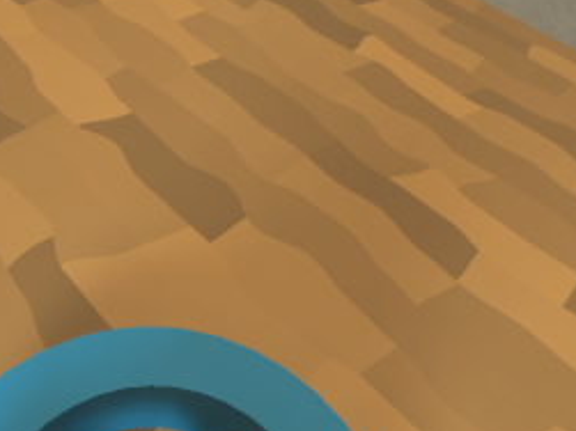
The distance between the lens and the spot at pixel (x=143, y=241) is 213 millimetres.
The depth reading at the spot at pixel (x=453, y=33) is 378 millimetres.
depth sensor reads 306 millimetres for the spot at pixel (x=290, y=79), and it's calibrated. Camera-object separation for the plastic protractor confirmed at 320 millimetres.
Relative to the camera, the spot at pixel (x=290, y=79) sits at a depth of 306 millimetres.
